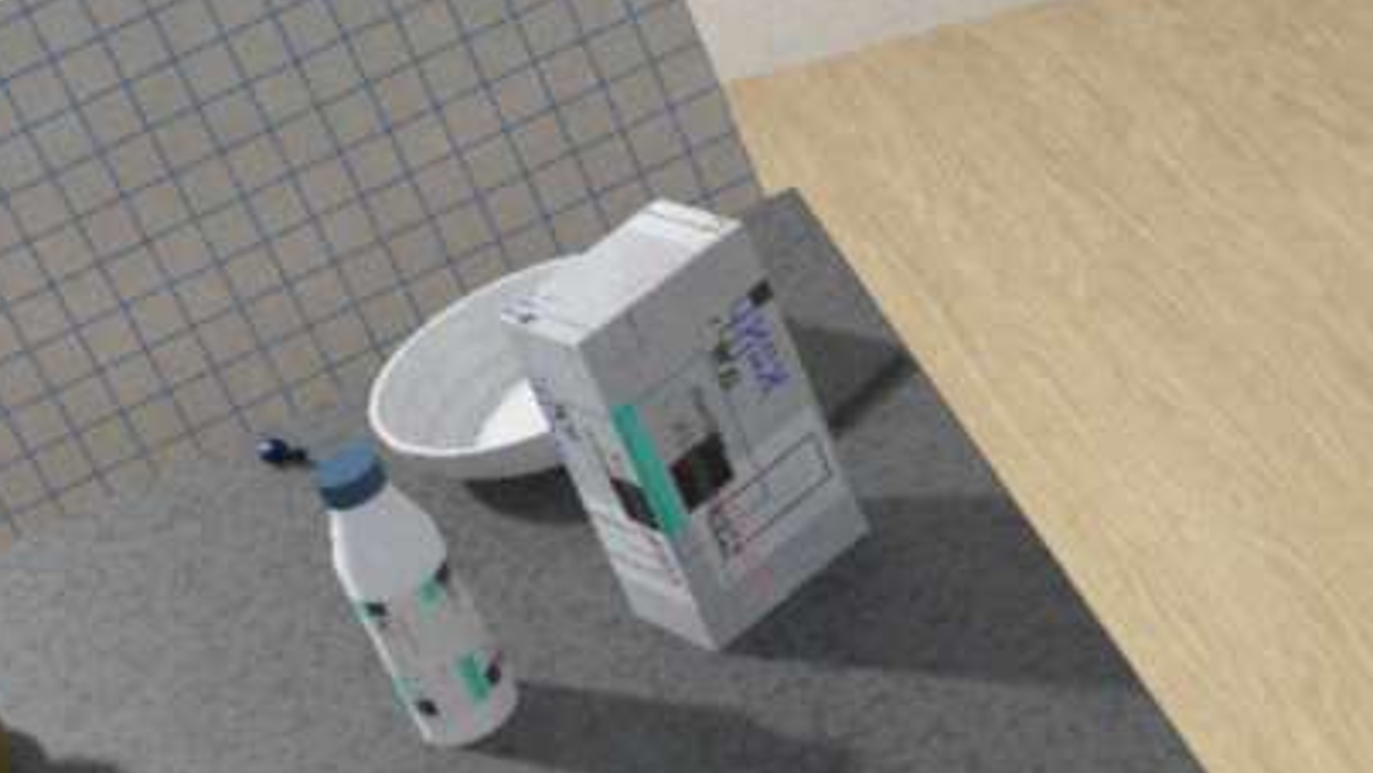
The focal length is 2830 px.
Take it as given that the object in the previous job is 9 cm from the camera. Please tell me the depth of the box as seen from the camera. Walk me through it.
True size ≈ 10.9 cm
Opposite edges: (573, 480), (801, 373)
Size in pixels = √((801 − 573)² + (480 − 373)²) = 252 px
Depth = focal length × true size ÷ size in pixels = 2830 × 10.9 ÷ 252 = 122.4 cm
